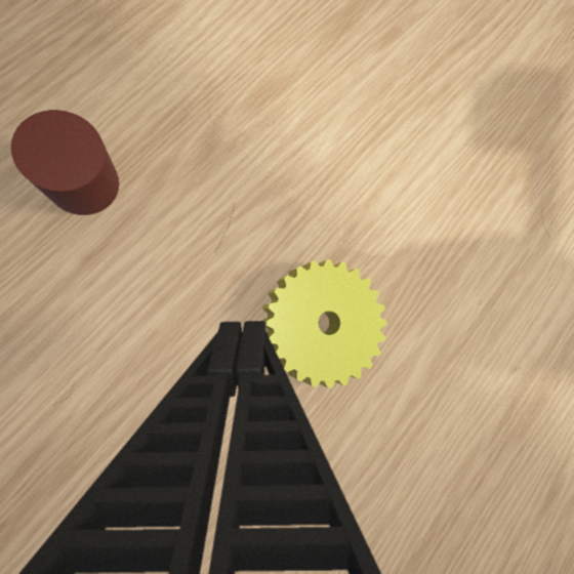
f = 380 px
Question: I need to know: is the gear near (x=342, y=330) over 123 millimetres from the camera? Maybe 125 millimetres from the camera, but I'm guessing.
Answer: Yes

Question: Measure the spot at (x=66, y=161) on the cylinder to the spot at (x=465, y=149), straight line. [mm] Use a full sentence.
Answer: Taking depth into account, the spot at (x=66, y=161) on the cylinder and the spot at (x=465, y=149) are 188 millimetres apart.

